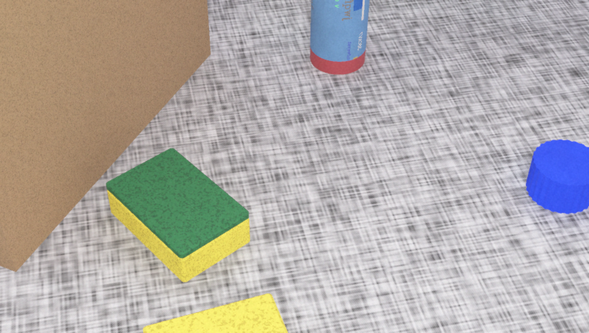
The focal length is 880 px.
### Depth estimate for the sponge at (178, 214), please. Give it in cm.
64.1 centimeters

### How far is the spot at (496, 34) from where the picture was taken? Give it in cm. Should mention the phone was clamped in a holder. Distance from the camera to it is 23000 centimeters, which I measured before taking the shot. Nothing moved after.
23000 centimeters can't be right. It looks like about 87.2 centimeters.

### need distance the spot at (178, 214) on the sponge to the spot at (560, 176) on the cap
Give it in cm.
29.2 centimeters

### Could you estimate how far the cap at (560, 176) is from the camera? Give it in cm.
67.6 centimeters

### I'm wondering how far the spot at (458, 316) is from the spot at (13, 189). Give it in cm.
32.1 centimeters

